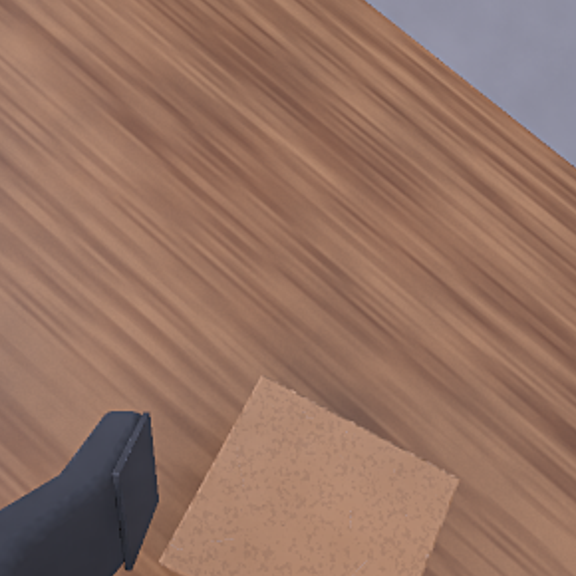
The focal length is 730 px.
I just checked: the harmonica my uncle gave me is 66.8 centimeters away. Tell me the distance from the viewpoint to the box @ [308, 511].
21.1 centimeters

